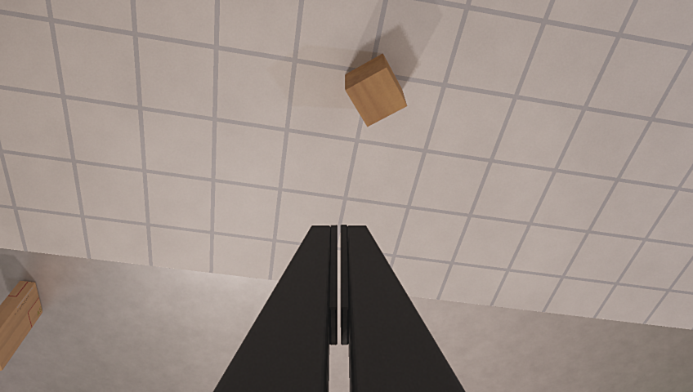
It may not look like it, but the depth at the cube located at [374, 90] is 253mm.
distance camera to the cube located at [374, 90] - 253mm
